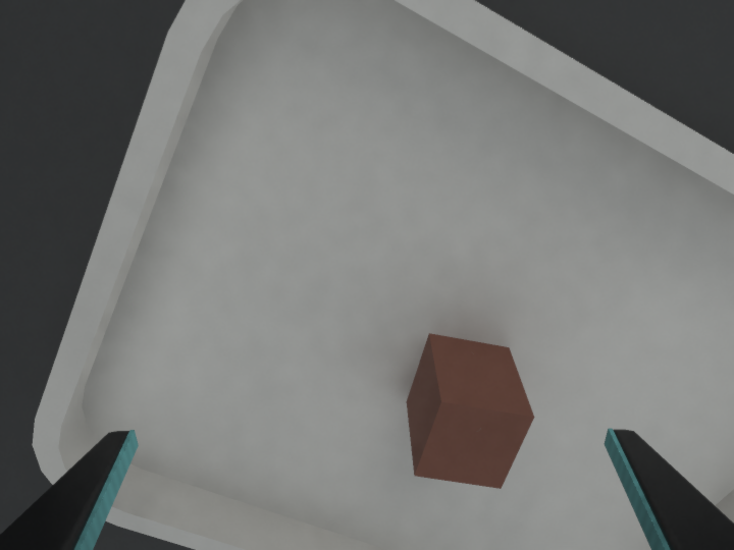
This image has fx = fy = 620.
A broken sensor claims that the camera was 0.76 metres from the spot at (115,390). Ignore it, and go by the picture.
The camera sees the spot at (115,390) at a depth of 0.152 metres.
